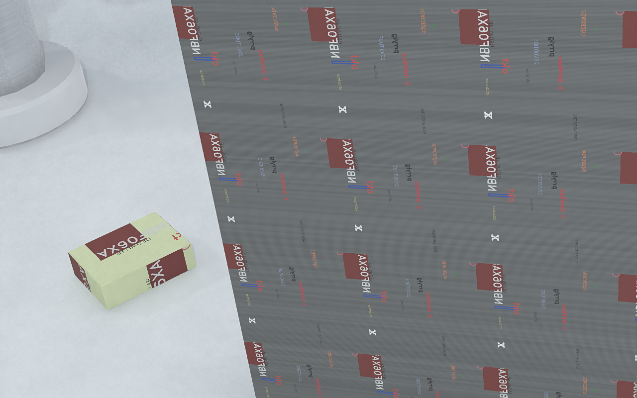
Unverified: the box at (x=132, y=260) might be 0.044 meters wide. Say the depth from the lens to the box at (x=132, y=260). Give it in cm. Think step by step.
True size ~ 7.5 cm
Edge pixels: (83, 283), (181, 235)
Size in pixels = sqrt((181 - 83)**2 + (283 - 235)**2) = 109 px
Focal length ~ 1190 px
Depth = focal length * true size / size in pixels = 1190 * 7.5 / 109 = 81.9 cm
